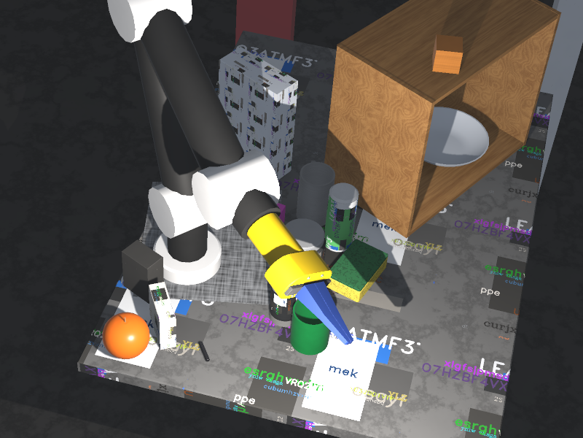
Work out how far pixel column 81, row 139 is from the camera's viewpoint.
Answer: 354 cm
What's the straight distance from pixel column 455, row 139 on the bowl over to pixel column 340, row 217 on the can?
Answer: 42 cm
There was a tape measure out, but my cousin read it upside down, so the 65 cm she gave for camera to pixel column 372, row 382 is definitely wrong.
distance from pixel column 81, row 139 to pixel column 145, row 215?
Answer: 39 cm
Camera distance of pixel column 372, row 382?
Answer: 192 cm
